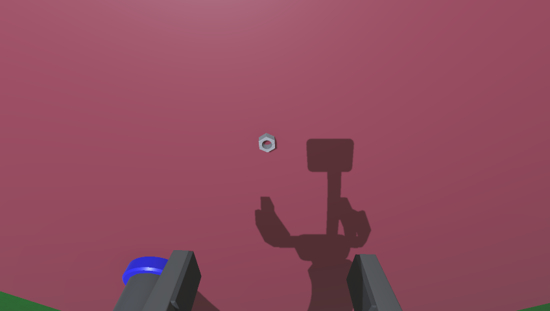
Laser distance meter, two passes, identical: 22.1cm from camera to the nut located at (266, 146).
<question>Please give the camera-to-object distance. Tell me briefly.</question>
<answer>The camera sees the nut located at (266, 146) at a depth of 22.1cm.</answer>
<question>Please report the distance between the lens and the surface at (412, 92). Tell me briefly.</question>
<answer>The depth of the surface at (412, 92) is 19.7cm.</answer>
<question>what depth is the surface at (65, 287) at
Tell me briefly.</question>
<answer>The surface at (65, 287) is at a depth of 37.6cm.</answer>
